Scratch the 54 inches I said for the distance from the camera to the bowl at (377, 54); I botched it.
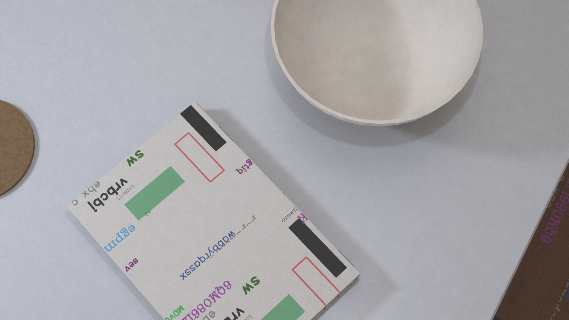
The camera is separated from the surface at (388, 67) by 30.6 inches.
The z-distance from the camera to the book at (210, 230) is 27.9 inches.
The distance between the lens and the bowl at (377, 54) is 30.8 inches.
